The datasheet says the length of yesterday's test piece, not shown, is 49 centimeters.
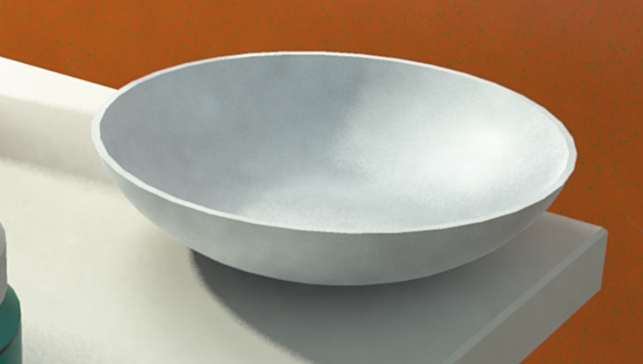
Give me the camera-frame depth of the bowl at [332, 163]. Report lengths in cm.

69.5

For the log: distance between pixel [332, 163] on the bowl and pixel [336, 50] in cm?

21.6

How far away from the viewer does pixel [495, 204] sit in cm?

64.9

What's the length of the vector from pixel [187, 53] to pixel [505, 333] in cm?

40.7

